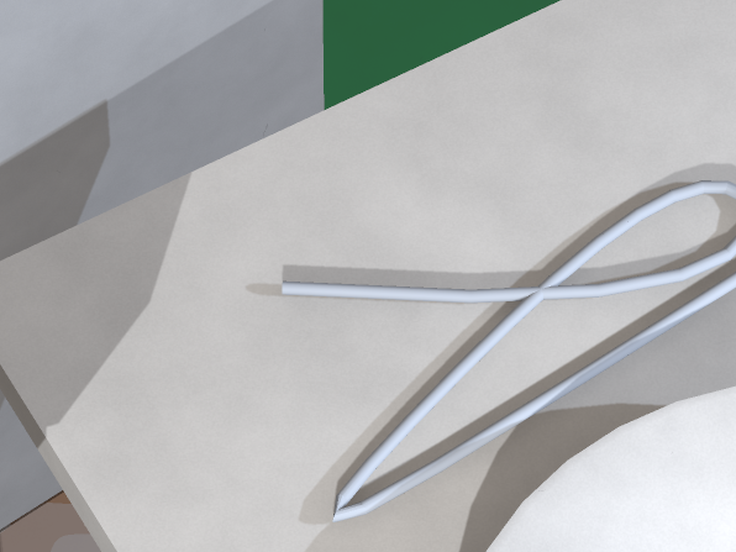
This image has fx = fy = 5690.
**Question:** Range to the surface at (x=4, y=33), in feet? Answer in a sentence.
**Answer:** It's about 7.6ft away.

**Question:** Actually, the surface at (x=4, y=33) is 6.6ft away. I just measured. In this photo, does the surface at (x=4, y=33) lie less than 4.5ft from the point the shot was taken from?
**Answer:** no

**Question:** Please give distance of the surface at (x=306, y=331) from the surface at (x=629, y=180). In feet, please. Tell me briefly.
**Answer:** Straight line: 0.3ft.

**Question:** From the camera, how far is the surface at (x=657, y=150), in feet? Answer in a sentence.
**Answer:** It's 5ft away.

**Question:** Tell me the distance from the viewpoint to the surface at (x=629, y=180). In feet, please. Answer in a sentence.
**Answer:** The depth is 5ft.

